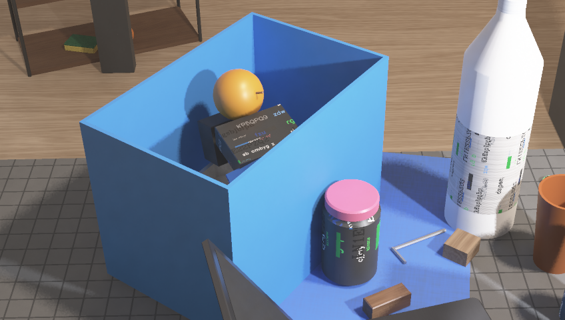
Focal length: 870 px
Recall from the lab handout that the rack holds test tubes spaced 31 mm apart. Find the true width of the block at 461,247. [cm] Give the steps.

Depth ≈ 105.1 cm
Endpoints: (446, 240), (476, 253)
Size in pixels = √((476 − 446)² + (253 − 240)²) = 33 px
Actual size = depth × size in pixels / focal length = 105.1 × 33 / 870 = 4.0 cm
